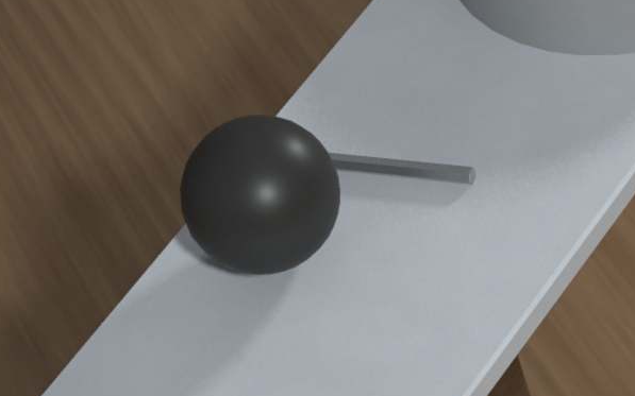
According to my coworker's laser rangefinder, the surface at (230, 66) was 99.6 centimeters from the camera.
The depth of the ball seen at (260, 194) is 62.7 centimeters.
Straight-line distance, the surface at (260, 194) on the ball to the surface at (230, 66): 37.2 centimeters.
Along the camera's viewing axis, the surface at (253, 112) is 97.7 centimeters out.
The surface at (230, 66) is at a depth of 99.6 centimeters.
